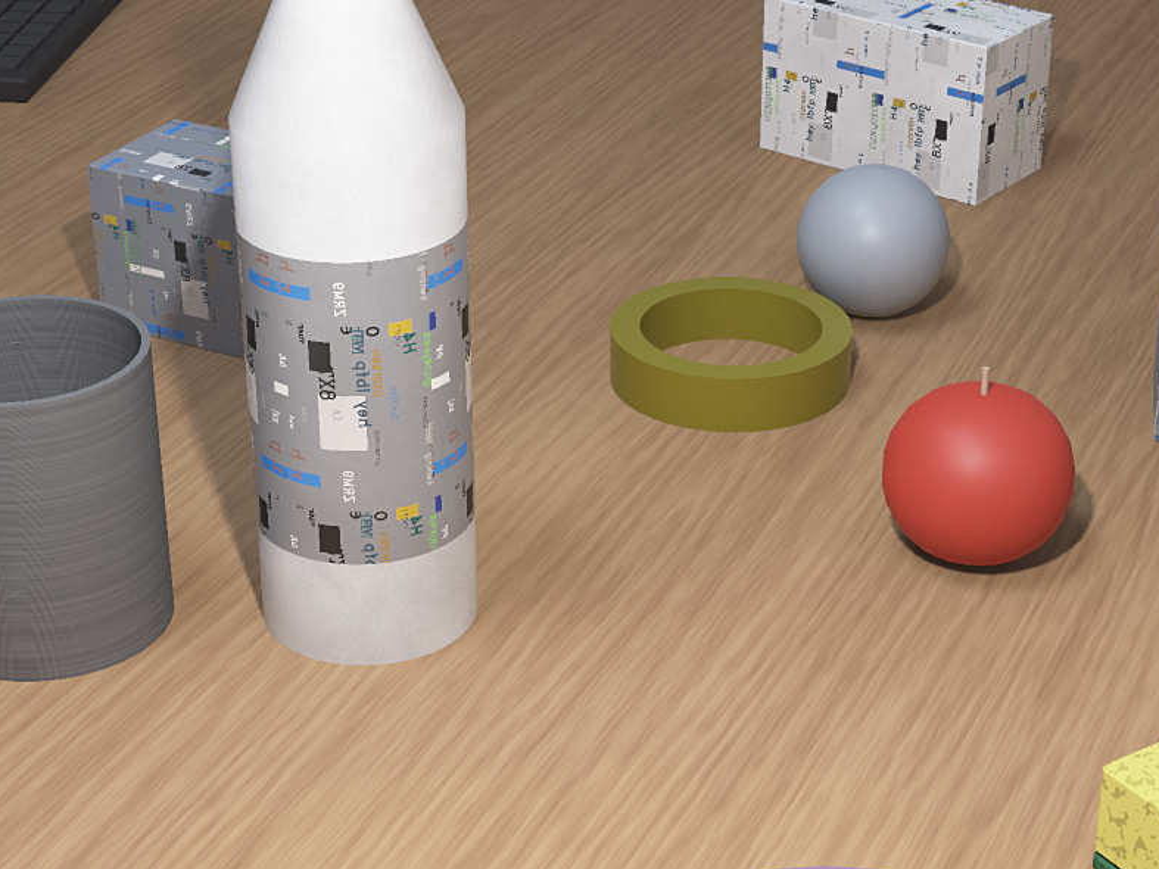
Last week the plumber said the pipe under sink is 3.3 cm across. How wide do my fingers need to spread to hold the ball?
6.5 cm
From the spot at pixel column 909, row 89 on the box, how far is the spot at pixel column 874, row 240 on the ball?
17.9 cm
